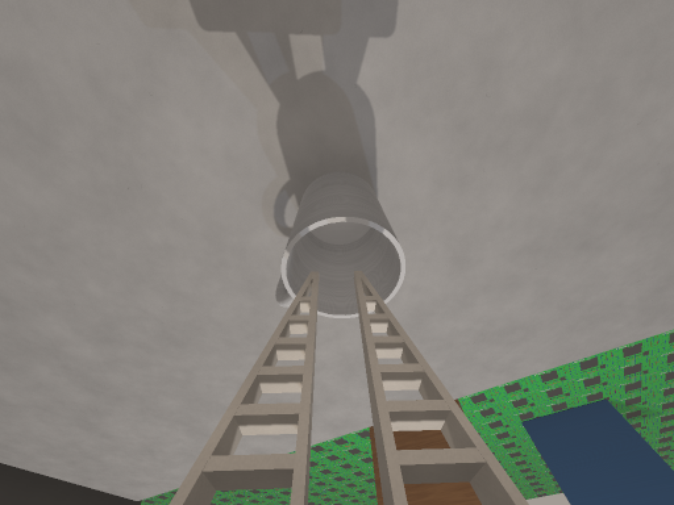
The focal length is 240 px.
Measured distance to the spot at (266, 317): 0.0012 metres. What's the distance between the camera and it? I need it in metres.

0.0012 metres can't be right. It looks like about 0.311 metres.

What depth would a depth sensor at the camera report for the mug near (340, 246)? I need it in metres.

0.248 metres.

